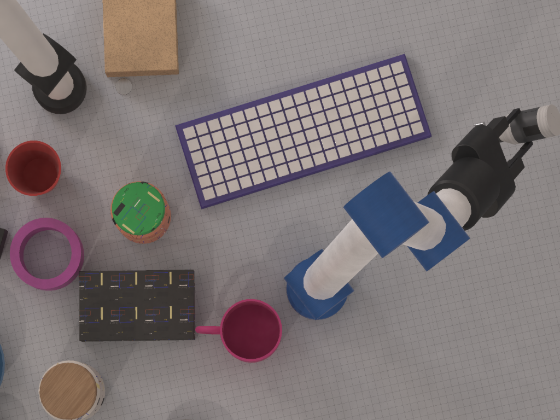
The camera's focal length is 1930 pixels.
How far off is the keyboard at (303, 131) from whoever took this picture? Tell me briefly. 2.86m, roughly.
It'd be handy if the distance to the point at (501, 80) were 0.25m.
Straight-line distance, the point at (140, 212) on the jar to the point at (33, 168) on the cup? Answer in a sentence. I'd say 0.22m.
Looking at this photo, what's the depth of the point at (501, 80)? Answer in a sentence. It's roughly 2.88m from the lens.
